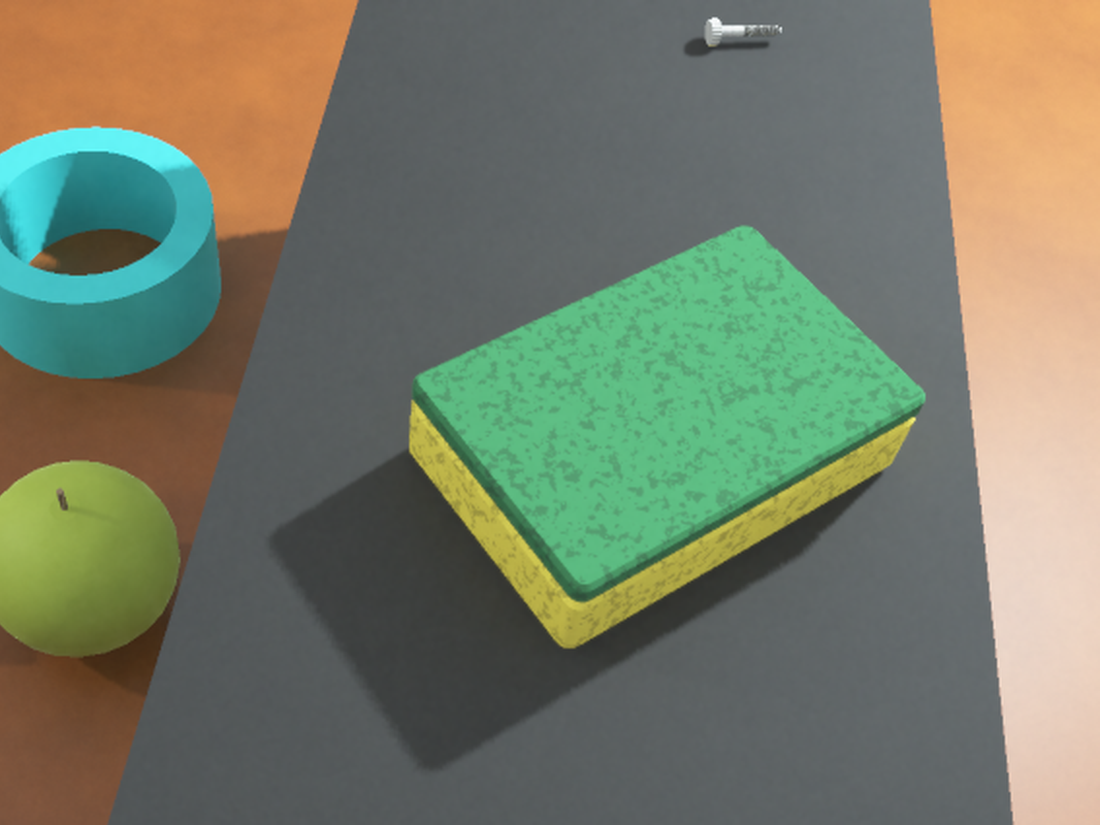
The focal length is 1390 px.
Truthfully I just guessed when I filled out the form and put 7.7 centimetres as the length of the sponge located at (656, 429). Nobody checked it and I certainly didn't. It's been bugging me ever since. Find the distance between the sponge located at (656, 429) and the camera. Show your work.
Real size ≈ 9.5 cm
Edge pixels: (469, 527), (839, 313)
Size in the image = √((839 − 469)² + (527 − 313)²) = 427 px
Distance = focal length × real size ÷ size in the image = 1390 × 9.5 ÷ 427 = 30.9 cm
